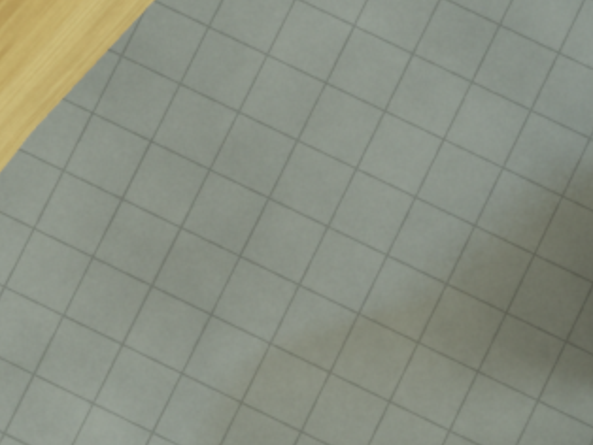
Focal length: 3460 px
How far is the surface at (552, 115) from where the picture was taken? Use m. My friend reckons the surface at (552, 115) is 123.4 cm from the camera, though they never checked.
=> 1.185 metres.
